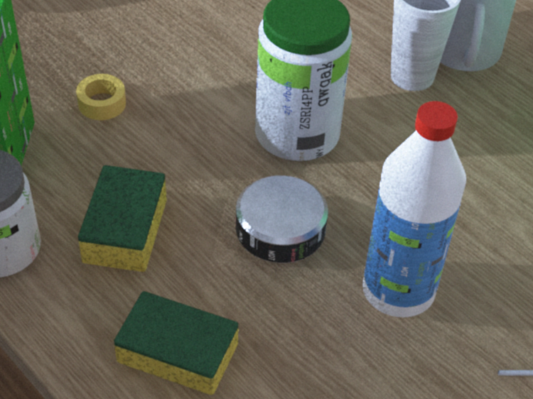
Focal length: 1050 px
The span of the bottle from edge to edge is 6 centimeters.
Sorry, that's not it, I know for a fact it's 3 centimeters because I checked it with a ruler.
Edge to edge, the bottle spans 3 centimeters.
